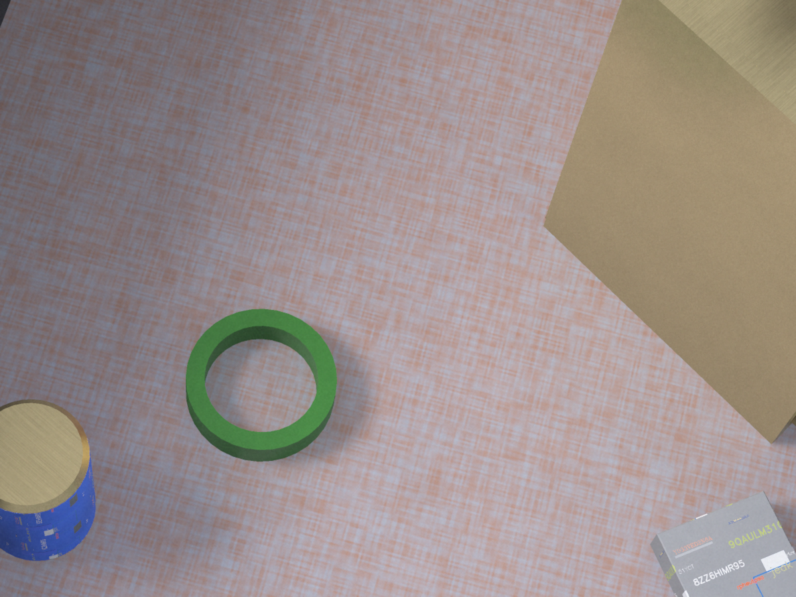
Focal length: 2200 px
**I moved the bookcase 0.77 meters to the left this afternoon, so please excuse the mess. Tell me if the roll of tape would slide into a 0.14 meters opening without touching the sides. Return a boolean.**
True

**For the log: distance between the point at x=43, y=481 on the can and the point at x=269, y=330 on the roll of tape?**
Approx. 0.22 meters.

